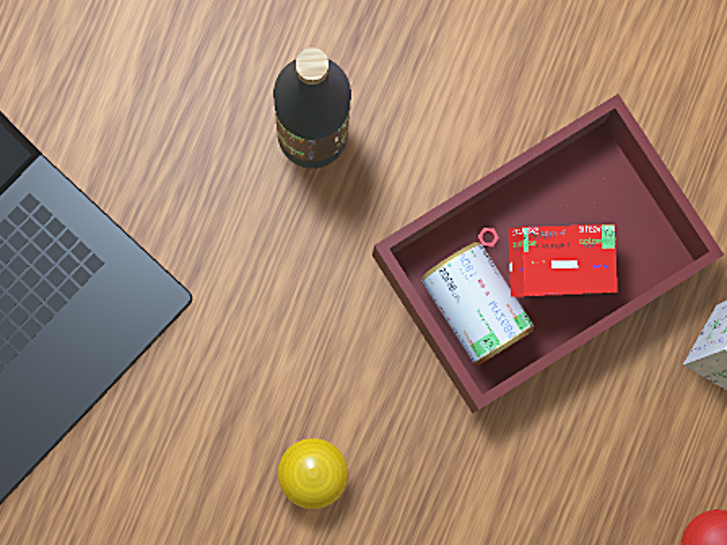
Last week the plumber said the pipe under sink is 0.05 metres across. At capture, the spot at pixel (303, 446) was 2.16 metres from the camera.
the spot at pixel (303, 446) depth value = 2.16 metres
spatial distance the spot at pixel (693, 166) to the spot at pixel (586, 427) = 0.37 metres
